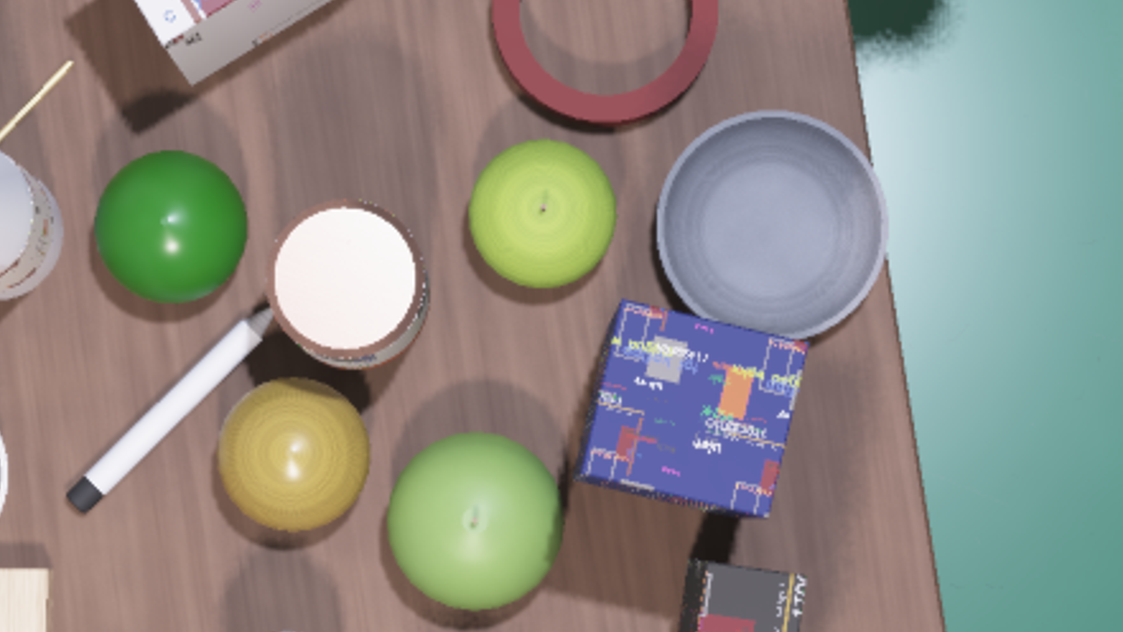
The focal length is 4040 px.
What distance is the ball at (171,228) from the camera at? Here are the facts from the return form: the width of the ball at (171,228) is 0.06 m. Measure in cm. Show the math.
True span = 6.0 cm (as stated)
Edges: (95, 226), (245, 226)
Apparent span = 245 − 95 = 150 px
Distance = focal length × true span / apparent span = 4040 × 6.0 / 150 = 161.6 cm
